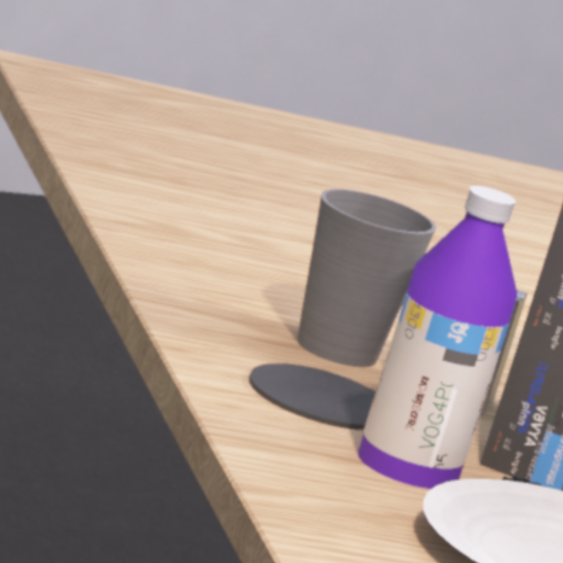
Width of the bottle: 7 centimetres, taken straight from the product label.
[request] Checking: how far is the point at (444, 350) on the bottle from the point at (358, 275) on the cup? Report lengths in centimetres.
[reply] 22
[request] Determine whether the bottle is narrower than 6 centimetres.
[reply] No
